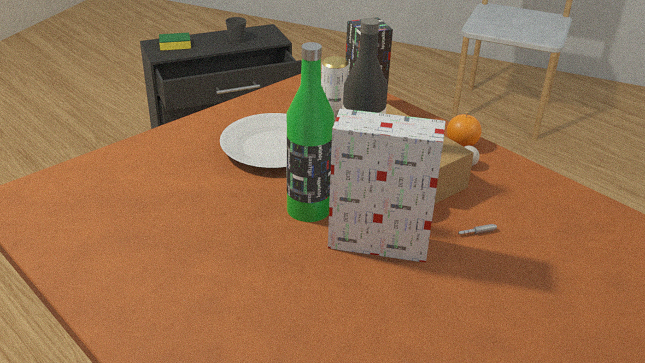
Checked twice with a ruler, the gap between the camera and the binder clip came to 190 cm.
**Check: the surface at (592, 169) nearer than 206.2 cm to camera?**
No

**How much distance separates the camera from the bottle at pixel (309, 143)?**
Along the camera's viewing axis, the bottle at pixel (309, 143) is 107.3 cm out.

